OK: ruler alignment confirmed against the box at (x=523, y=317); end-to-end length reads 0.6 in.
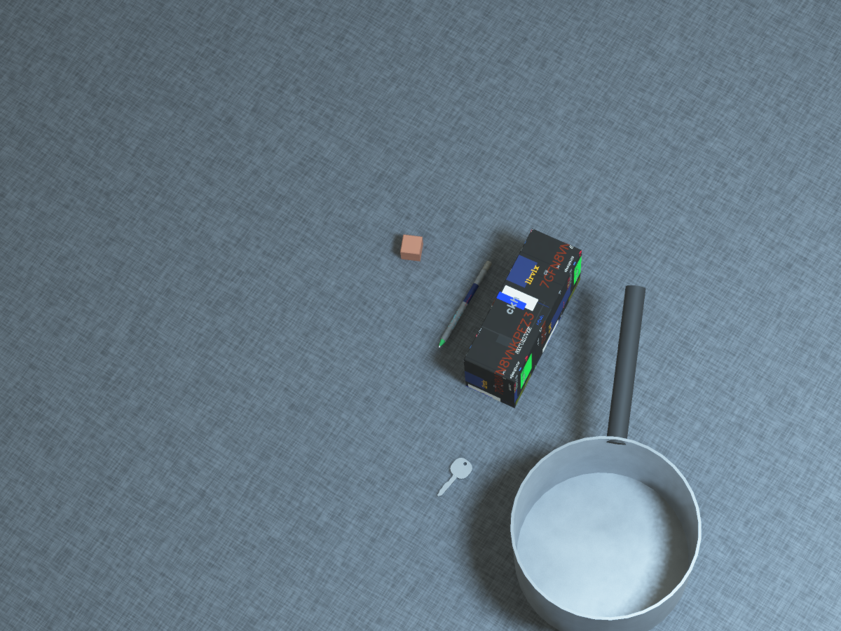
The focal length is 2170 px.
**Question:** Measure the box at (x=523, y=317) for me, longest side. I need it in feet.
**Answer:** It looks closer to 0.6 feet, so I'd double-check that 0.6 in.

